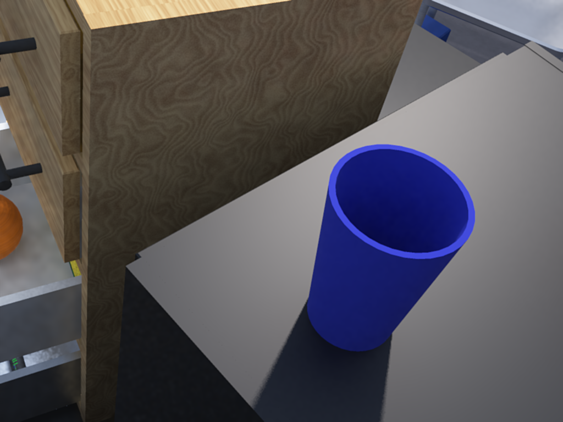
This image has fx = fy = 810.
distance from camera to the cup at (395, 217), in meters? 0.401 metres
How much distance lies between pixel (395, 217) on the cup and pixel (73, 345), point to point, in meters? 0.546 metres
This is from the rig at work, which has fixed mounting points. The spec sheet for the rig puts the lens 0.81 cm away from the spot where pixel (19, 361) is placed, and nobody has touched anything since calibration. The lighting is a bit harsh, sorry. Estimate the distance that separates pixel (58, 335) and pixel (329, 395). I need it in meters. 0.387 metres
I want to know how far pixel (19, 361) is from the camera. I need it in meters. It looks closer to 0.814 metres, so I'd double-check that 0.81 cm.
